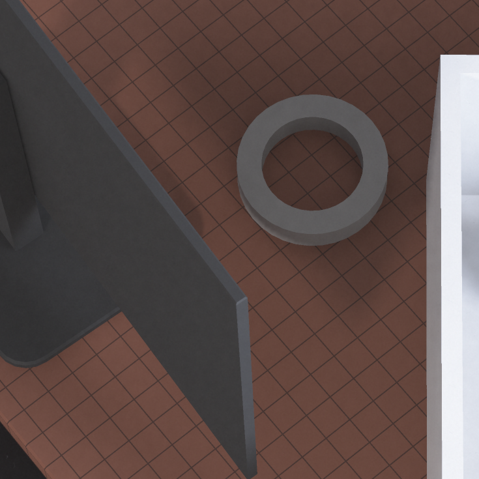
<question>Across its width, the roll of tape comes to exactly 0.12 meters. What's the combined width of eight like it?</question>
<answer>0.96 meters</answer>
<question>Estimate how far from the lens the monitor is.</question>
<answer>2 meters</answer>
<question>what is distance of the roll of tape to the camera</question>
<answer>2.16 meters</answer>
